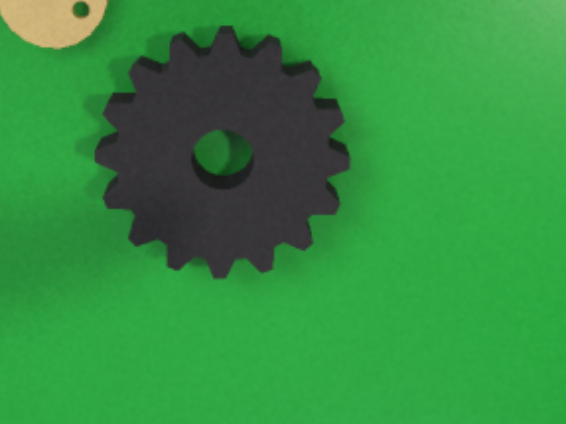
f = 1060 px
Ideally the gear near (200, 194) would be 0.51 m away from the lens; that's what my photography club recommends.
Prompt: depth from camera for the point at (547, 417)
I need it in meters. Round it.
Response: about 0.27 m

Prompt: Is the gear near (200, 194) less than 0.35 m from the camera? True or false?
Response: true

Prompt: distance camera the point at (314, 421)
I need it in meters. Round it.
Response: about 0.27 m

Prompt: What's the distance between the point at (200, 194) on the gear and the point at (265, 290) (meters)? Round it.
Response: about 0.03 m

